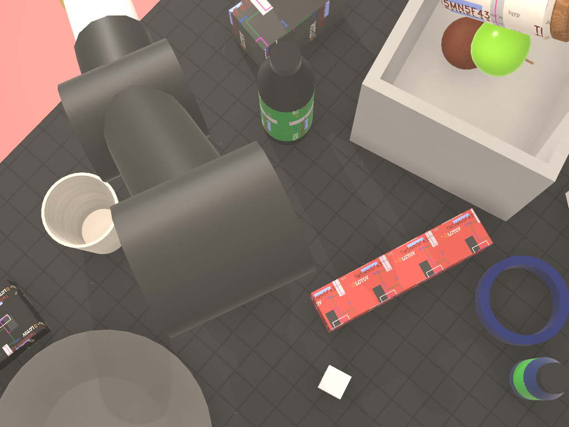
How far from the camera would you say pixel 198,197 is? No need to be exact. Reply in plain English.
Approximately 0.37 meters.

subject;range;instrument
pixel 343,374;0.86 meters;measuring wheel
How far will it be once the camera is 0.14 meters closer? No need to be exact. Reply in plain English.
That would be 0.72 meters.

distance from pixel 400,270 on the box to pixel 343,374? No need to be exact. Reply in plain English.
It comes to 0.13 meters.

